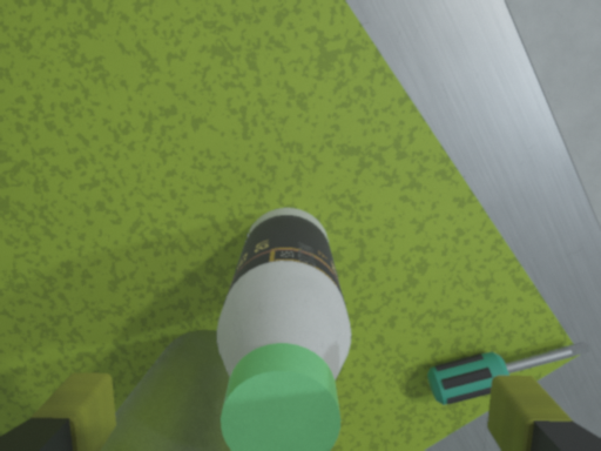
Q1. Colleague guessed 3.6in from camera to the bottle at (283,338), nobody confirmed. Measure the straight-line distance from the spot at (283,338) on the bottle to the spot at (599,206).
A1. 52.9in

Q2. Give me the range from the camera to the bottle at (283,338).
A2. 5in

